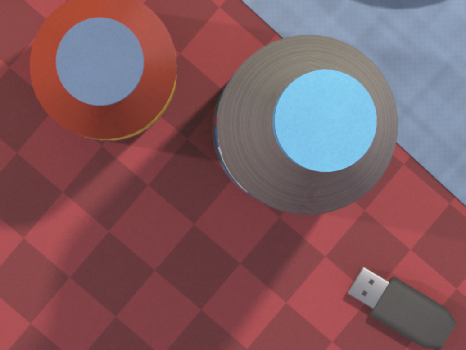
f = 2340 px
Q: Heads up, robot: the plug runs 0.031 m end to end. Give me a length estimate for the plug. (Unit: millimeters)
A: 31
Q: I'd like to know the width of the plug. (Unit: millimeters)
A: 13
